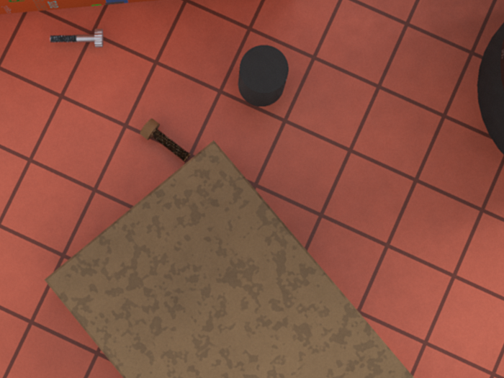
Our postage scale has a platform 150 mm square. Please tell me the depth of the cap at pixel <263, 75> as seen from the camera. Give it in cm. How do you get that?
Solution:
Real size ≈ 1.7 cm
Edge pixels: (239, 72), (286, 78)
Apparent size = √((286 - 239)² + (78 - 72)²) = 47 px
Focal length ≈ 1260 px
Depth = focal length × real size / apparent size = 1260 × 1.7 / 47 = 45.6 cm
